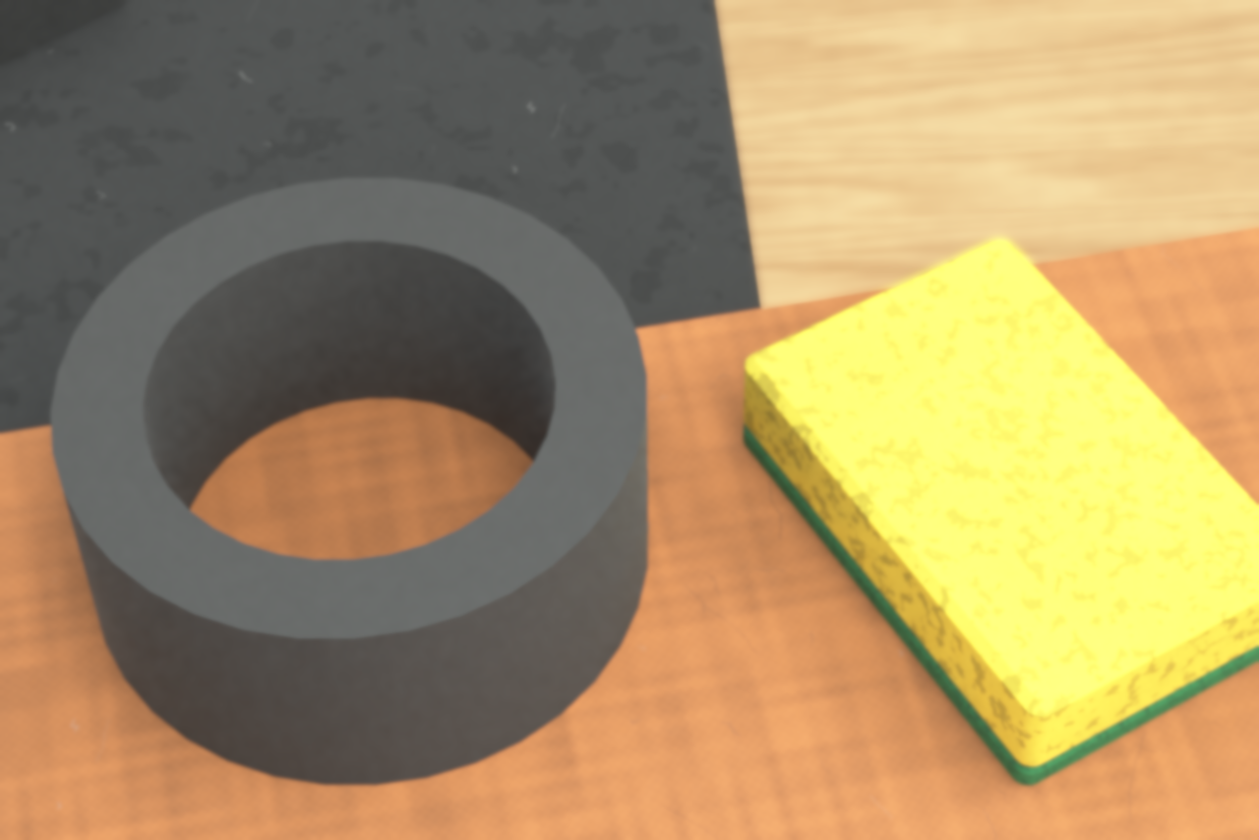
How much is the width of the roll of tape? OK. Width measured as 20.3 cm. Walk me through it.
Real size = 20.3 cm (from the question)
No estimate is needed, so the answer is 20.3 cm.
